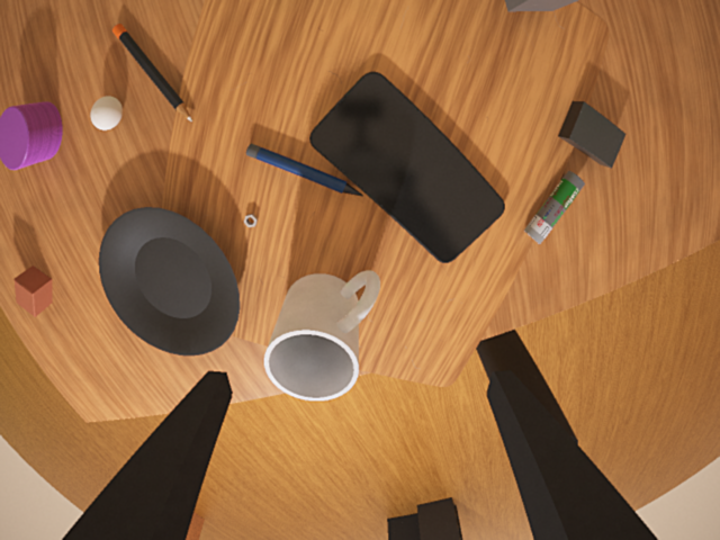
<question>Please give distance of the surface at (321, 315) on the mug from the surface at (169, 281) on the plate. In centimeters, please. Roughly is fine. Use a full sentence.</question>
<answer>Measured point to point, the surface at (321, 315) on the mug and the surface at (169, 281) on the plate are 16 cm apart.</answer>
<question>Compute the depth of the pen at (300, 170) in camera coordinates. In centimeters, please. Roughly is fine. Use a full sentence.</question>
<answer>In camera coordinates, the pen at (300, 170) has a depth of 24 cm.</answer>
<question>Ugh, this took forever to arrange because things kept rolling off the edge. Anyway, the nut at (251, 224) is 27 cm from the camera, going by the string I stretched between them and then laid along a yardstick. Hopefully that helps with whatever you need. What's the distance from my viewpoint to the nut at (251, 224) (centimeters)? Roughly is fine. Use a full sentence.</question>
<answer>The range from the camera to the nut at (251, 224) is 27 cm.</answer>
